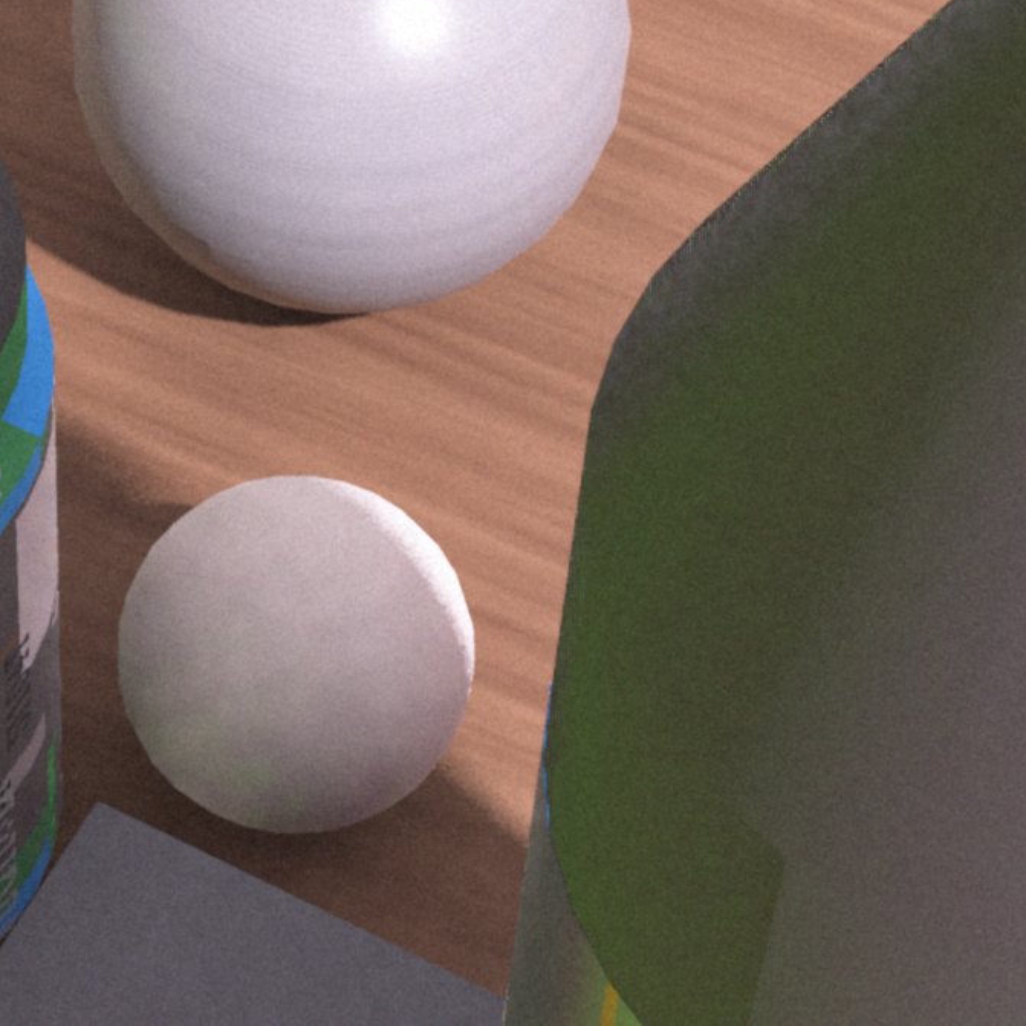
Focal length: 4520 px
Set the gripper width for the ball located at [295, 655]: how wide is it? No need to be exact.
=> About 4 centimeters.
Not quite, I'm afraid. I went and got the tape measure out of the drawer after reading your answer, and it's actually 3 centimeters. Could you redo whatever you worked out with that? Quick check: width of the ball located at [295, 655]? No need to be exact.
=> 3 centimeters.
